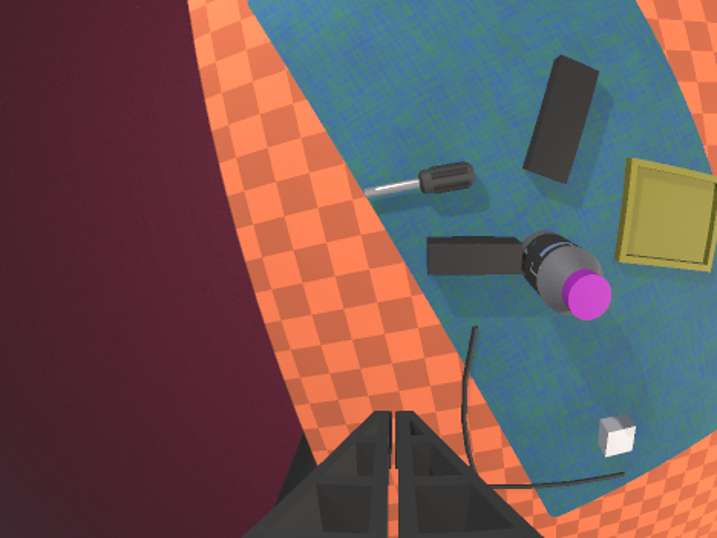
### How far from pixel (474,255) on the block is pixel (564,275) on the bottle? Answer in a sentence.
The segment joining pixel (564,275) on the bottle and pixel (474,255) on the block has a length of 7.8 cm.

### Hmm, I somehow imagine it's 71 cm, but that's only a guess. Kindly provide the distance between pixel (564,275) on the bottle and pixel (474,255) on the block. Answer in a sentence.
Taking depth into account, pixel (564,275) on the bottle and pixel (474,255) on the block are 7.8 cm apart.

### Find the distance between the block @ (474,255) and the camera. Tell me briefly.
The camera is separated from the block @ (474,255) by 30.7 cm.

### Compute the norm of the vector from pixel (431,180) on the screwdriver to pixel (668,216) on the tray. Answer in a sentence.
The segment joining pixel (431,180) on the screwdriver and pixel (668,216) on the tray has a length of 22.1 cm.

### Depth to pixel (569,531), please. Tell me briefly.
The distance from the camera to pixel (569,531) is 40.6 cm.

